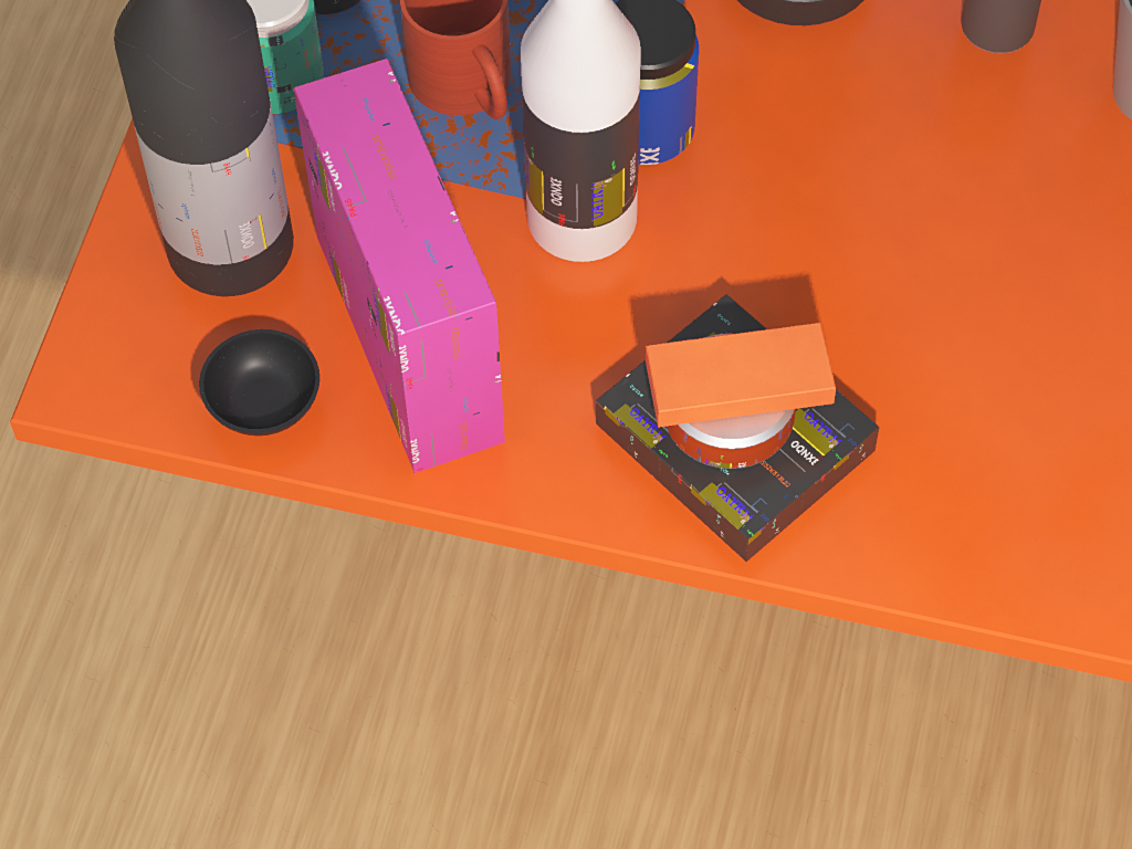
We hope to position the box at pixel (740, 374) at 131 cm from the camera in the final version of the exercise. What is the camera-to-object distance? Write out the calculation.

Physical span ≈ 5.3 cm
Opposite edges: (735, 334), (746, 414)
Apparent span = sqrt((746 - 735)^2 + (414 - 334)^2) = 81 px
Focal length ≈ 2720 px
Distance = focal length * physical span / apparent span = 2720 * 5.3 / 81 = 178.0 cm
